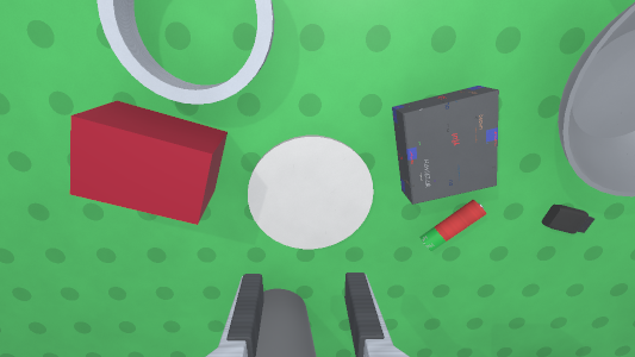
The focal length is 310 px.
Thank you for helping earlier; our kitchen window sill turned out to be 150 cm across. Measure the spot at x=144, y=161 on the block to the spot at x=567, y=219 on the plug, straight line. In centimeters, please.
30.9
